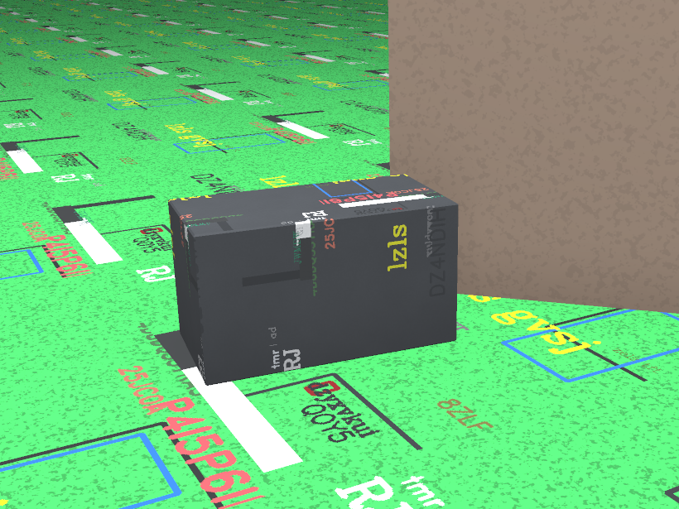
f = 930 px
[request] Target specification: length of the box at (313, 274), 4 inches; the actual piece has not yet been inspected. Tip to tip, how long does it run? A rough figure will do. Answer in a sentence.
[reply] The longest visible dimension of the box at (313, 274) is 5 inches.
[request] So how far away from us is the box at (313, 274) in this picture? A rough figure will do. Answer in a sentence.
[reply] The distance between the lens and the box at (313, 274) is 17 inches.
